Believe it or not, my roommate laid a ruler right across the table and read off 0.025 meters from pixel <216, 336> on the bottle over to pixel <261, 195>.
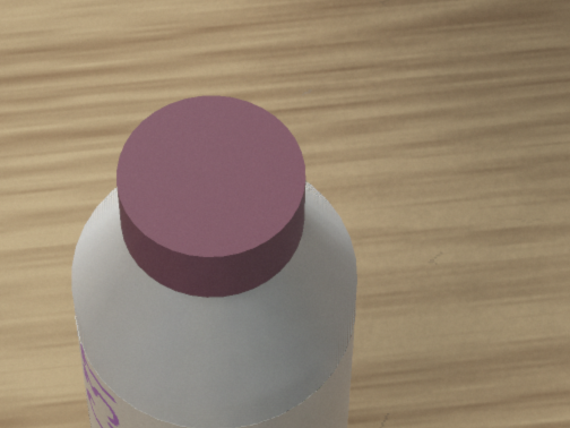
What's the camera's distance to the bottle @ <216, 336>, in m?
0.377
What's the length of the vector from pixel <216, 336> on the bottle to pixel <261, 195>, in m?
0.025
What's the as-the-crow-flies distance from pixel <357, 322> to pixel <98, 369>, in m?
0.087
